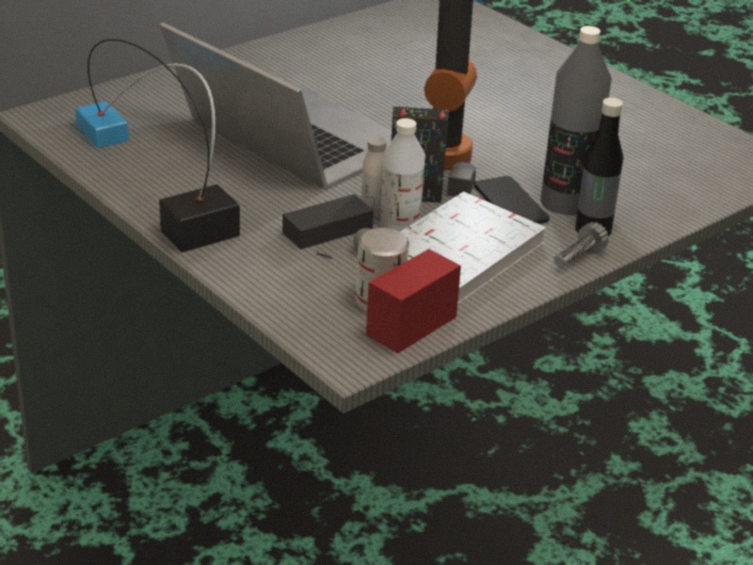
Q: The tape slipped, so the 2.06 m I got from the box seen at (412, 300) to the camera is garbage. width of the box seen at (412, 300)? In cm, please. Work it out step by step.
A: Depth: about 202.8 cm
Opposite edges: (394, 268), (432, 331)
Size in pixels = sqrt((432 - 394)^2 + (331 - 268)^2) = 74 px
Focal length: about 1410 px
True size = depth * size in pixels / focal length = 202.8 * 74 / 1410 = 10.6 cm
